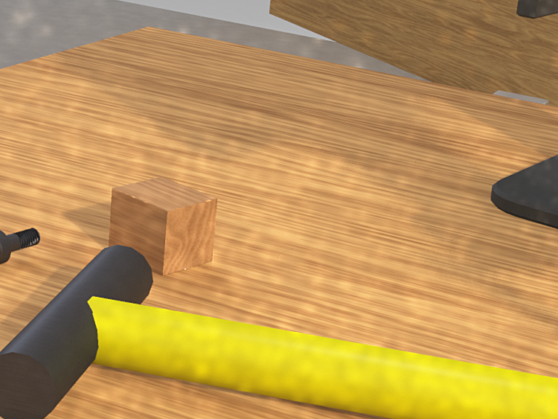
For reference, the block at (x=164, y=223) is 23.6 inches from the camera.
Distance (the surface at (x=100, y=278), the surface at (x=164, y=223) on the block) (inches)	3
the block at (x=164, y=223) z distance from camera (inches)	23.6
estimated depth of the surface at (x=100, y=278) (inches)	20.8
